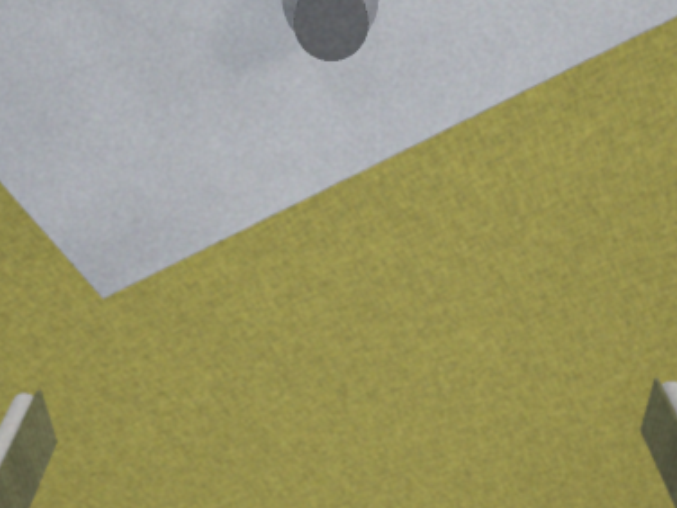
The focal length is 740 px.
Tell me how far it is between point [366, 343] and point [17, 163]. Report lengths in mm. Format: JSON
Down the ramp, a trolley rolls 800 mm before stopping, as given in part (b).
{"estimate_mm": 1345}

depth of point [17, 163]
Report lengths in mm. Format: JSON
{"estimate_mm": 460}

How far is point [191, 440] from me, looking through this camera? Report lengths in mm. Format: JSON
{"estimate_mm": 1910}

